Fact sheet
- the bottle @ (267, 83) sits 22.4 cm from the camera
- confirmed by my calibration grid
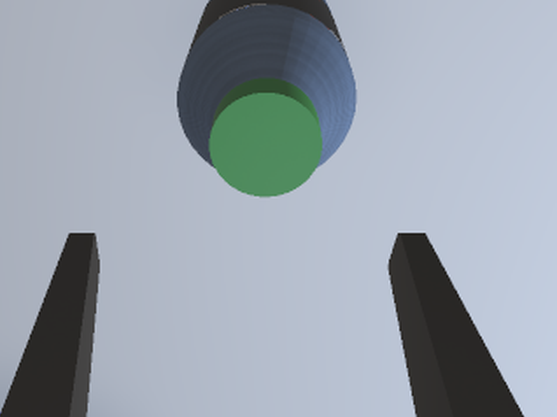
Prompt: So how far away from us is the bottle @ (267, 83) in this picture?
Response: 22.4 cm

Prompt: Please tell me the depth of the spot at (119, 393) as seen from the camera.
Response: 43.6 cm

